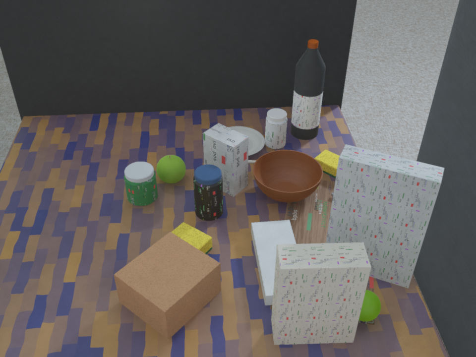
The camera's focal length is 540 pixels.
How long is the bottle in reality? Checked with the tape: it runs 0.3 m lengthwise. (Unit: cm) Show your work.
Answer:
Physical size = 30.0 cm (from the question)
There's nothing to calculate: the length is 30.0 cm.
